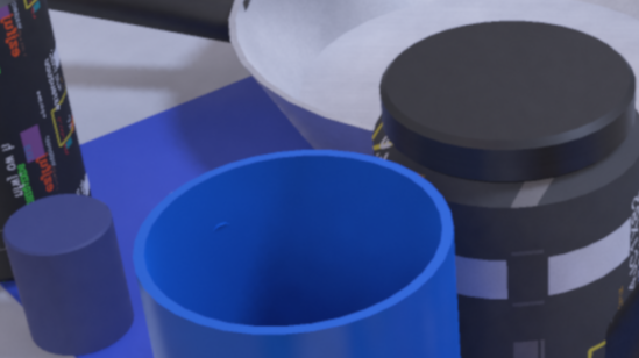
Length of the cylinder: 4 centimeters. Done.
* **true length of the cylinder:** 4 centimeters
